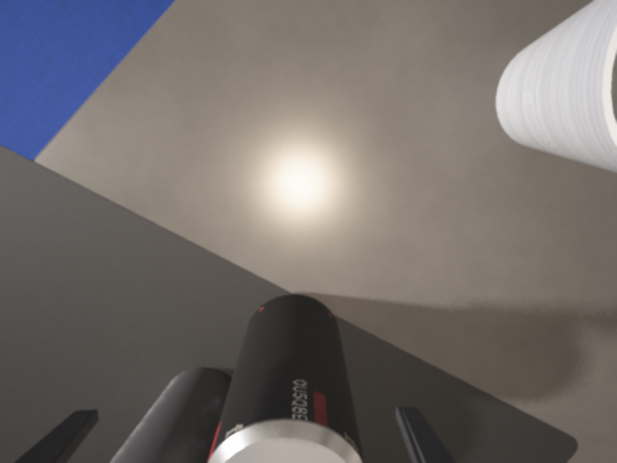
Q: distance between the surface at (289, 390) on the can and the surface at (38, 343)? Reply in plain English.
approx 21.5 centimeters

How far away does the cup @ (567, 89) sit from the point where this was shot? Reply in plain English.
14.7 centimeters.

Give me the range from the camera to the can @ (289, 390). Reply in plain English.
Close to 15.1 centimeters.

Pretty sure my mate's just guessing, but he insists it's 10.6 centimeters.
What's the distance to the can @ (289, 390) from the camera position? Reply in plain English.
Estimated at 15.1 centimeters.

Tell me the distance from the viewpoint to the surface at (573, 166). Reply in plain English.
Depth: 23.1 centimeters.

